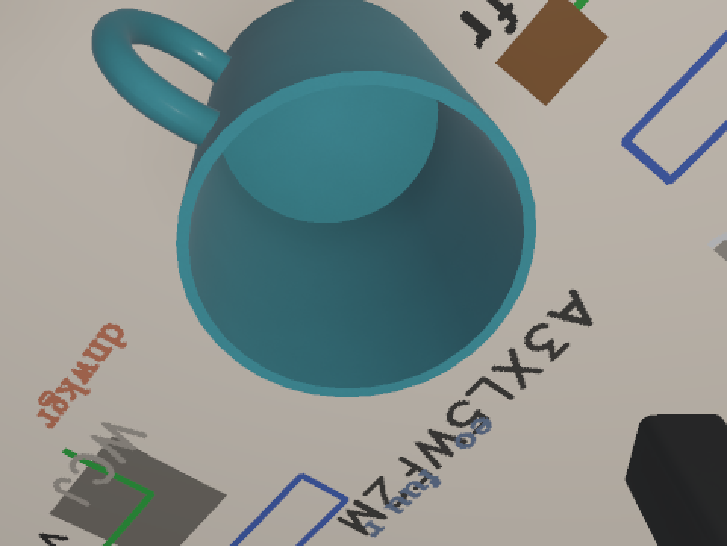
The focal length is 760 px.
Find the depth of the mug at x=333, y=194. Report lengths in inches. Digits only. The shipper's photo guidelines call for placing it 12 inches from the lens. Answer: 11.5
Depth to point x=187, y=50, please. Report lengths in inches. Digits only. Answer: 9.3
